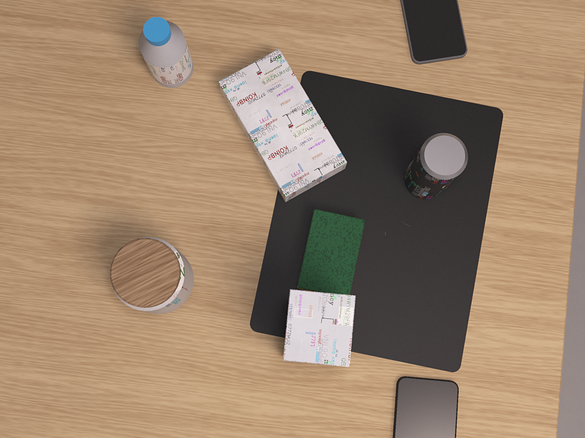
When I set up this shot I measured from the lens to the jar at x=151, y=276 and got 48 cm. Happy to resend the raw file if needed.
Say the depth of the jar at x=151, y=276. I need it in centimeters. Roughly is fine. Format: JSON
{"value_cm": 48}
